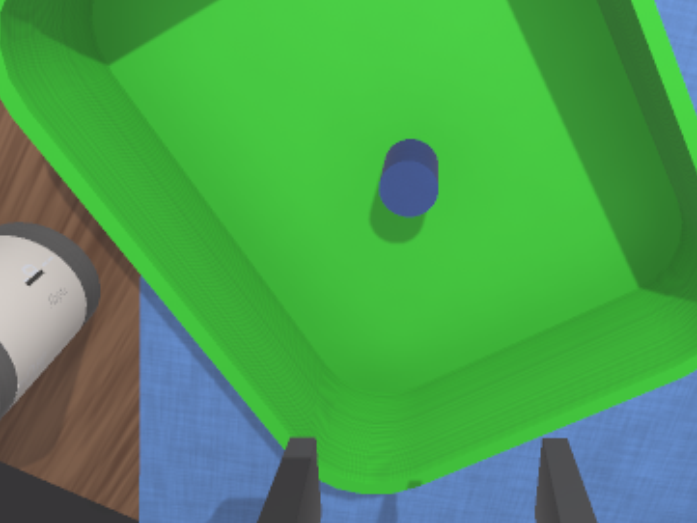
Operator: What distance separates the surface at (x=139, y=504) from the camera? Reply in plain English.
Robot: The camera is 41.5 cm from the surface at (x=139, y=504).
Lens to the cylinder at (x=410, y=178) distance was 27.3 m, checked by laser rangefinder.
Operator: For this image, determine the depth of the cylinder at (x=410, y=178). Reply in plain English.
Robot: 27.3 m can't be right. It looks like about 27.3 cm.
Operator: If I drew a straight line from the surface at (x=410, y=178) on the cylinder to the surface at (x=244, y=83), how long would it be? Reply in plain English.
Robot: roughly 8.2 cm
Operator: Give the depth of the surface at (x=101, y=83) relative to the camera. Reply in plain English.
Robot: It's about 29 cm away.
